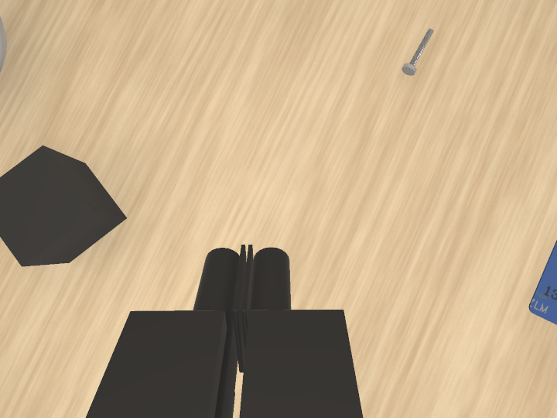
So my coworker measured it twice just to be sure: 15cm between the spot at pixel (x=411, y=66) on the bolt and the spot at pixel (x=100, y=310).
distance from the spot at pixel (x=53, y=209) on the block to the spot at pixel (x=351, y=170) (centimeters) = 10
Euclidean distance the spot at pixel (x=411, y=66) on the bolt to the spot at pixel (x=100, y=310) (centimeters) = 15
